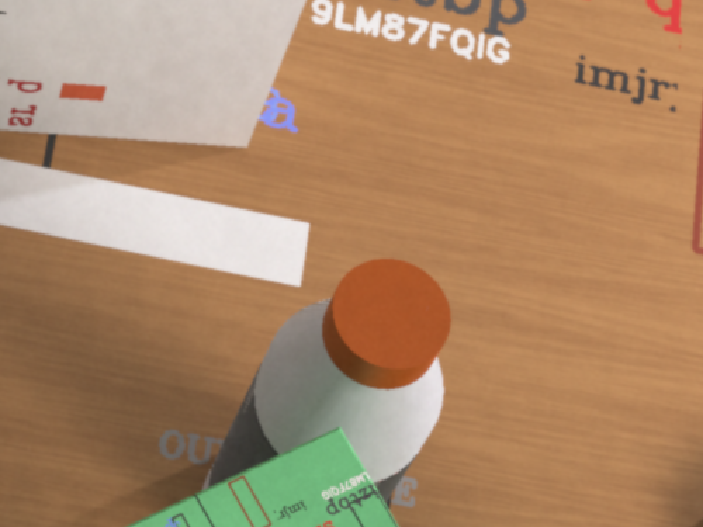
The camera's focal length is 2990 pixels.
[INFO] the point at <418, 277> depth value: 74.4 cm.
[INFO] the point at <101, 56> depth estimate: 85.6 cm.
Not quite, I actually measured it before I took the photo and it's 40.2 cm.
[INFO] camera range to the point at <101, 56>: 40.2 cm.
